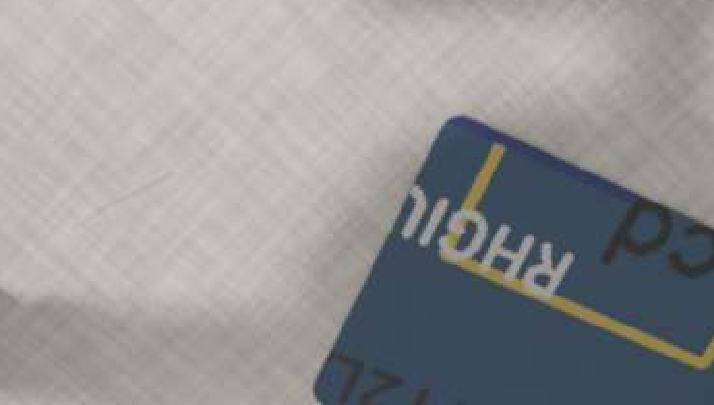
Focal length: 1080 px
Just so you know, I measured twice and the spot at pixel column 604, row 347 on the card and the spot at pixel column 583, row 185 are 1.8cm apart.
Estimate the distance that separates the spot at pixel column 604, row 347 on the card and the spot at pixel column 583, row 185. 1.8cm.
